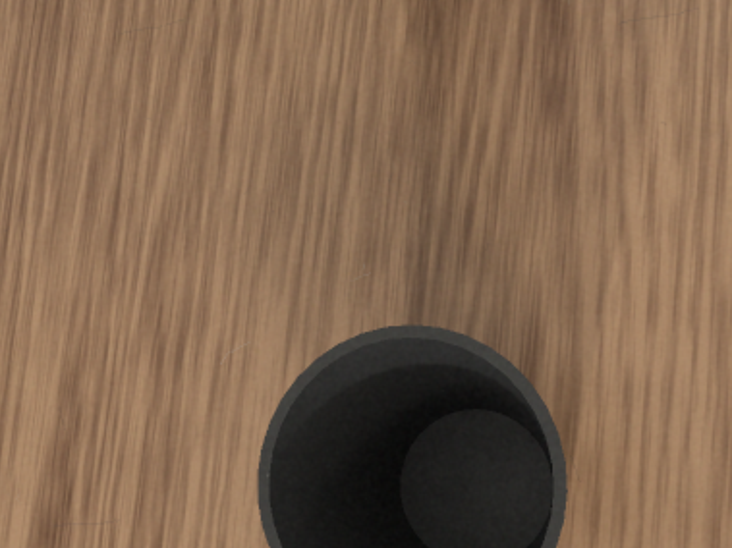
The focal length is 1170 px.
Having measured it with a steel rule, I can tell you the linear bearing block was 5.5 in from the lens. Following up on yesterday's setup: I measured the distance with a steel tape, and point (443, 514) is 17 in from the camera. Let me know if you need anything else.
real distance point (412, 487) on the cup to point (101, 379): 5.6 in
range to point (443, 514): 17 in
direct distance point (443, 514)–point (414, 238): 4.2 in
